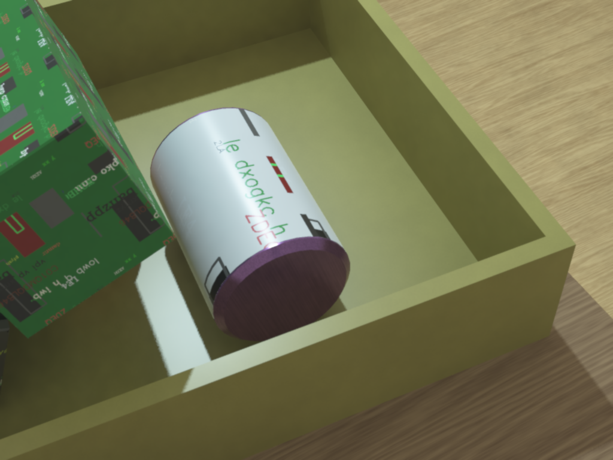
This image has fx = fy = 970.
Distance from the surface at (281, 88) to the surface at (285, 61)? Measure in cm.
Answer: 2.7
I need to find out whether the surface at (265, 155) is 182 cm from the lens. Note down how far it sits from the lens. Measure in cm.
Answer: 49.9
